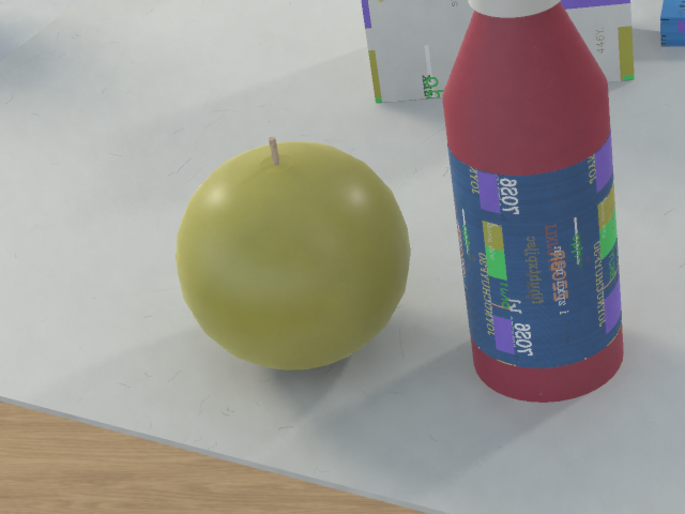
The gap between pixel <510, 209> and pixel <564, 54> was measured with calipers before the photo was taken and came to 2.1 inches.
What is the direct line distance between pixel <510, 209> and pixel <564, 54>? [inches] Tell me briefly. Straight line: 2.1 inches.
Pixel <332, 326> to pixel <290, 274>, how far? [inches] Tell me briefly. Straight line: 1 inch.
